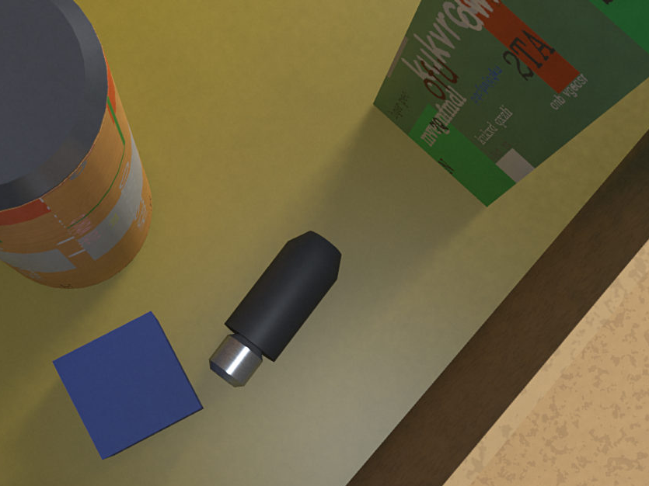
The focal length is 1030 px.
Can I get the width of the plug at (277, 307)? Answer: Somewhere near 1.9 cm.
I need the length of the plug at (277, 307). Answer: Maybe 5.4 cm.
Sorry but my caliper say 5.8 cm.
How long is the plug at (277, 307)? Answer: 5.8 cm.
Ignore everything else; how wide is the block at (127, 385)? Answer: 3.5 cm
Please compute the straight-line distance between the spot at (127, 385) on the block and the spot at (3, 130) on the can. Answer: 12.1 cm
